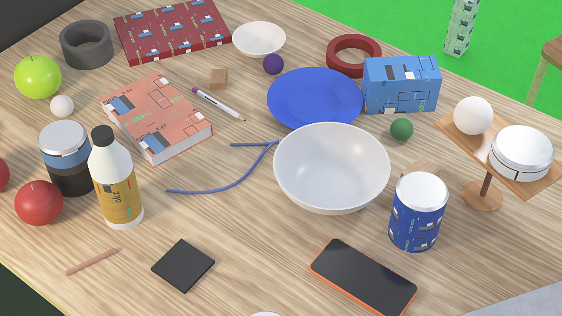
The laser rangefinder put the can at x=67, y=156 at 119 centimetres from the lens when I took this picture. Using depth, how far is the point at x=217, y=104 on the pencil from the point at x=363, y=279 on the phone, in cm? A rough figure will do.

It comes to 50 centimetres.

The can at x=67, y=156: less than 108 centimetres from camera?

no

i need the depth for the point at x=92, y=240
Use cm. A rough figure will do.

It's 121 centimetres away.

